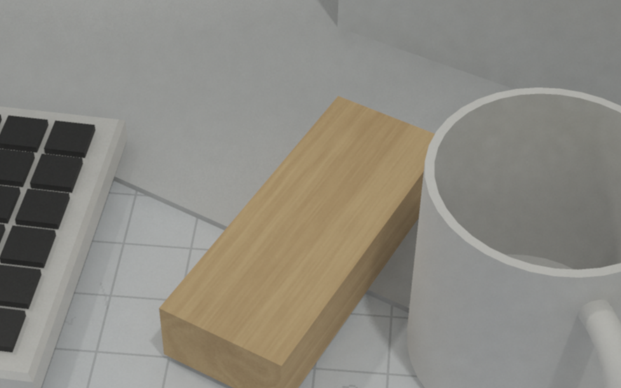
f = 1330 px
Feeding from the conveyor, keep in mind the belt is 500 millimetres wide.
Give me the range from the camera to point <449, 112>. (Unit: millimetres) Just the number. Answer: 560
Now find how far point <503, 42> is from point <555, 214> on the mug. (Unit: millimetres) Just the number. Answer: 105
